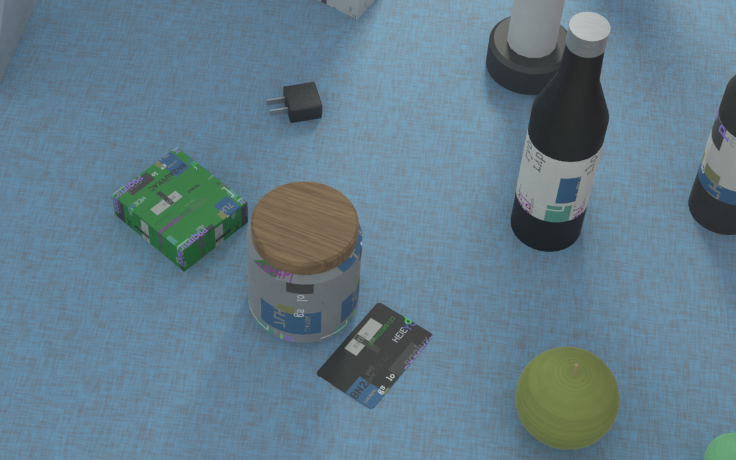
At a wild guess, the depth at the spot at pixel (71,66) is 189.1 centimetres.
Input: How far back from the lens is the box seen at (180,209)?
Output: approx. 122.5 centimetres
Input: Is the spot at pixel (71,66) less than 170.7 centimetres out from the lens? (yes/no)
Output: yes
